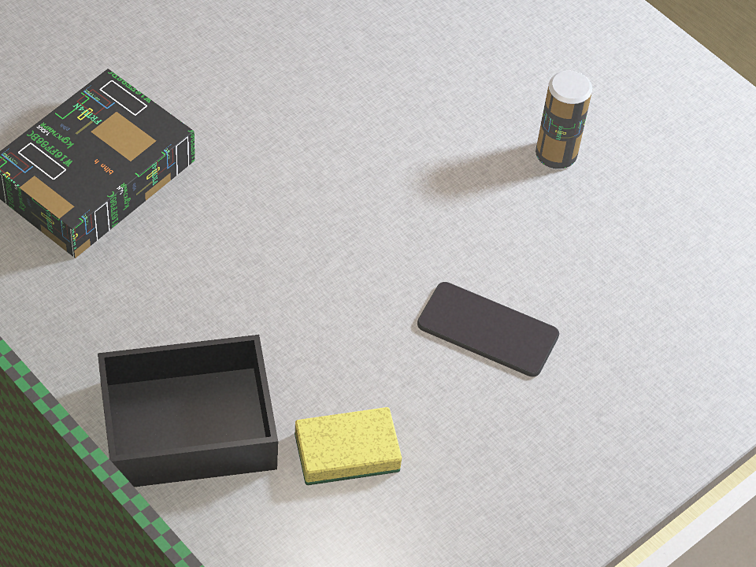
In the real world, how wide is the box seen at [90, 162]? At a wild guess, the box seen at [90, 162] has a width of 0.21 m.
0.22 m
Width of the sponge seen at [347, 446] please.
0.08 m
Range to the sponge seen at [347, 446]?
2.16 m
